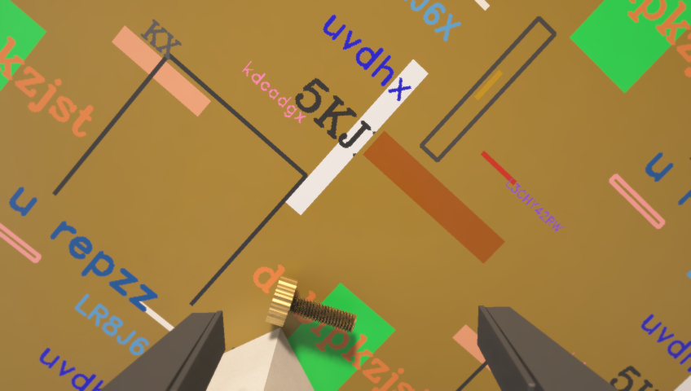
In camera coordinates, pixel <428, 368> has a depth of 21 cm.
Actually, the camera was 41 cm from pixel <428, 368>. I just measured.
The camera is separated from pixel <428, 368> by 41 cm.
